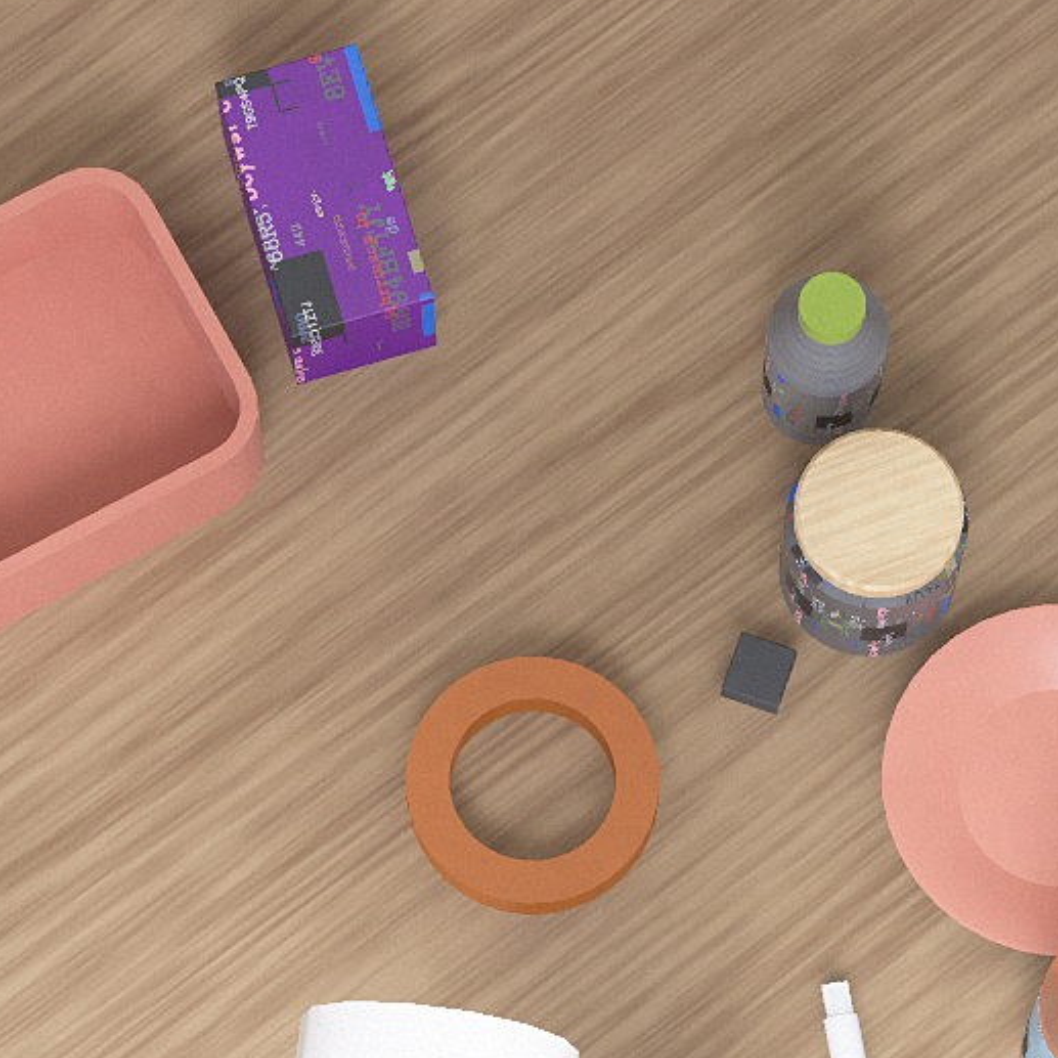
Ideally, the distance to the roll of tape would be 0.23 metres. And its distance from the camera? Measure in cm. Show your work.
Actual size ~ 11.4 cm
Opposite edges: (406, 785), (657, 785)
Size in pixels = 657 - 406 = 251 px
Focal length ~ 6070 px
Depth = focal length * actual size / size in pixels = 6070 * 11.4 / 251 = 275.7 cm
